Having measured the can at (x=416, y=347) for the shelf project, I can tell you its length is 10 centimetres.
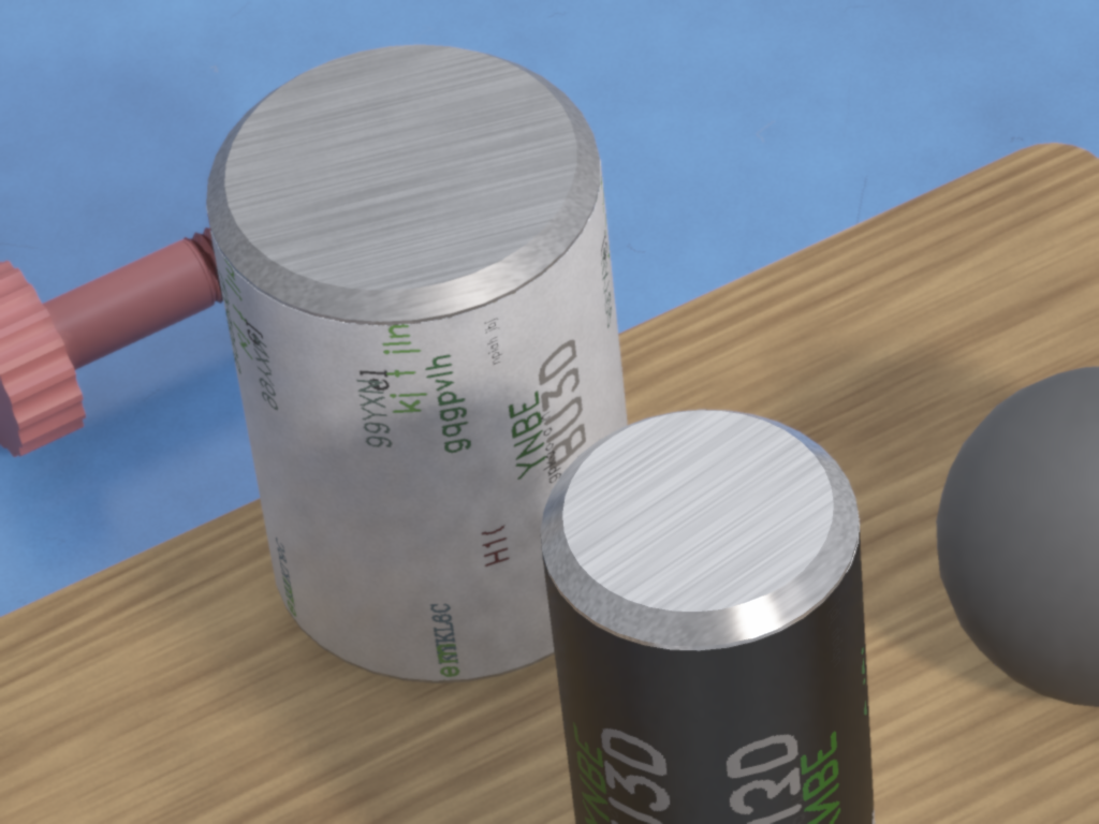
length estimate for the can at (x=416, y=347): 10 centimetres
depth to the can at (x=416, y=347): 69.5 centimetres
